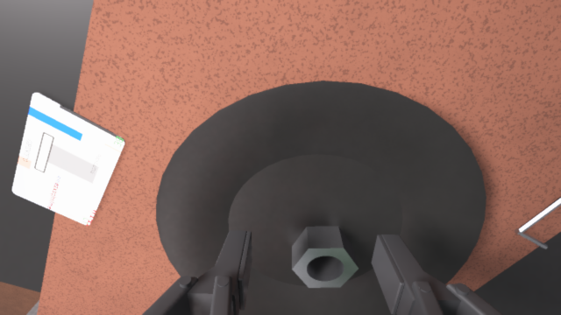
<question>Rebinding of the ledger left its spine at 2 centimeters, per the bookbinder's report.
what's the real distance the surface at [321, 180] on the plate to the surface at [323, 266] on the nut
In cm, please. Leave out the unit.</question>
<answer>7</answer>
